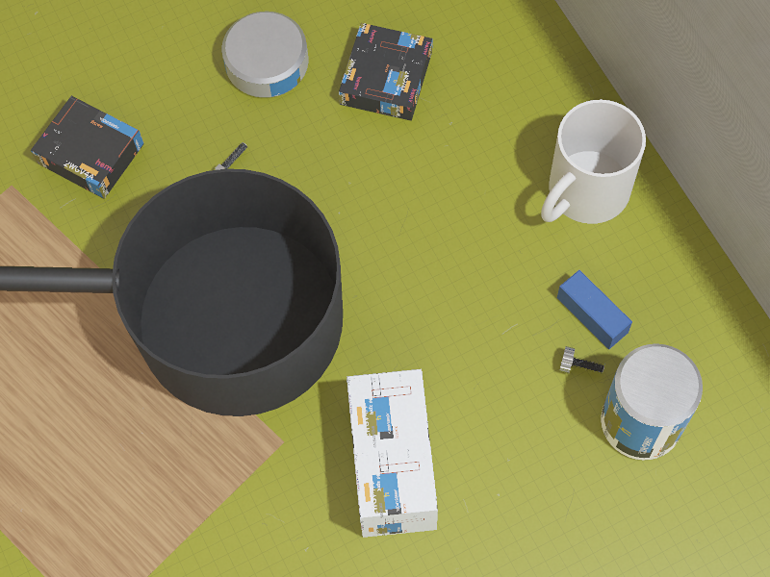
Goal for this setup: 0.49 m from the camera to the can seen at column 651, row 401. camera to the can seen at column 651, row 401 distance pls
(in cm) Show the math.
Actual size ≈ 7.1 cm
Edge pixels: (612, 382), (689, 421)
Apparent size = sqrt((689 - 612)^2 + (421 - 382)^2) = 86 px
Focal length ≈ 1460 px
Distance from the camera = focal length * actual size / apparent size = 1460 * 7.1 / 86 = 120.5 cm
